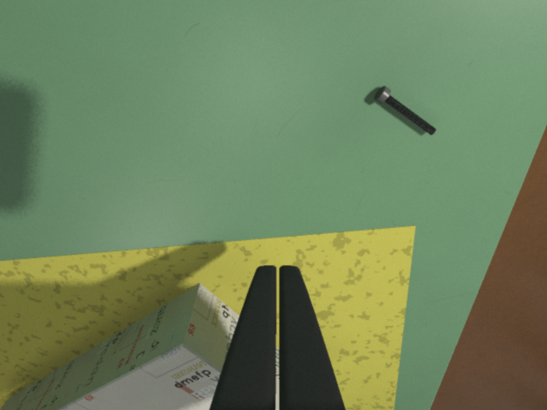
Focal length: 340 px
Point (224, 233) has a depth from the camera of 0.158 m.
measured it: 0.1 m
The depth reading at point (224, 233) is 0.1 m.
